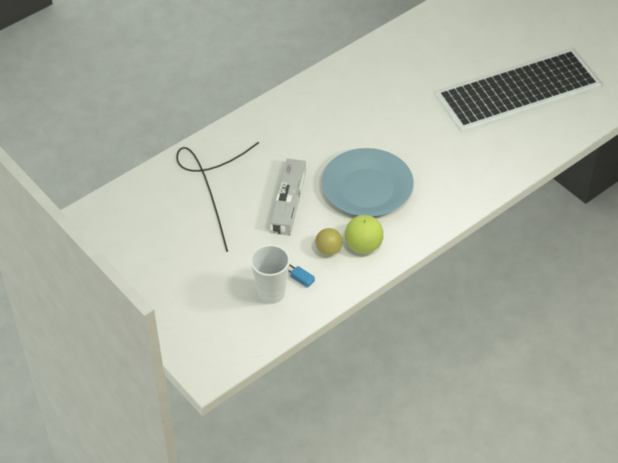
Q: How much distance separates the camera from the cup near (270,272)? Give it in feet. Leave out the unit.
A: 9.1
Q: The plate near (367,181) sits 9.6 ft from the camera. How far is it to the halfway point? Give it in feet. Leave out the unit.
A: 4.8
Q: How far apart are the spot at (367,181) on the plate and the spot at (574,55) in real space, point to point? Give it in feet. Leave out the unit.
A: 2
